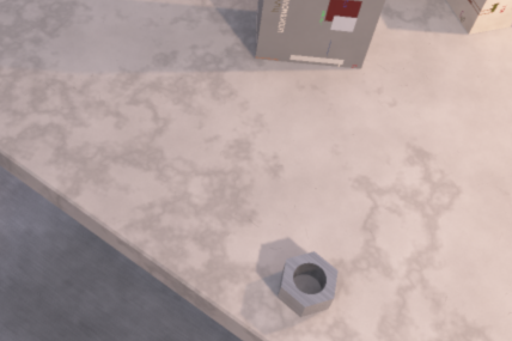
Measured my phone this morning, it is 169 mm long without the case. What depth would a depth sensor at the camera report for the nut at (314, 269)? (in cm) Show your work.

Real span ≈ 3.8 cm
Endpoints: (282, 279), (333, 289)
Span in the image = √((333 − 282)² + (289 − 279)²) = 52 px
Focal length ≈ 660 px
Depth = focal length × real span / span in the image = 660 × 3.8 / 52 = 48.2 cm
